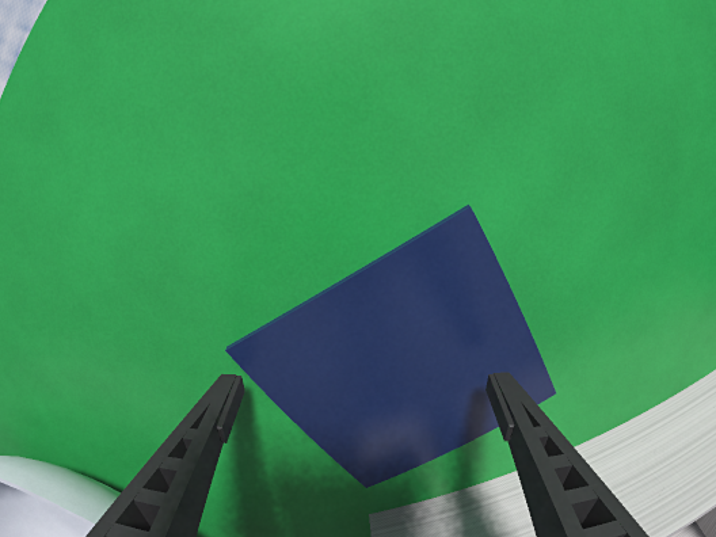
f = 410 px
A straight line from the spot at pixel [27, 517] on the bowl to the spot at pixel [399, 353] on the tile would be 8.8 inches long.
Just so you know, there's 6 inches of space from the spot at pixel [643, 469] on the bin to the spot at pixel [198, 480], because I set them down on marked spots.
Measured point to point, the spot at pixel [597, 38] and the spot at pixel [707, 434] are 6 inches apart.
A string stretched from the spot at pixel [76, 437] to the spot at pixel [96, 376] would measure 1.6 inches.
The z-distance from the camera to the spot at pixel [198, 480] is 2.9 inches.
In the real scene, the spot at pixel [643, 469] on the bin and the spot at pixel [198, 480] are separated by 6 inches, point to point.
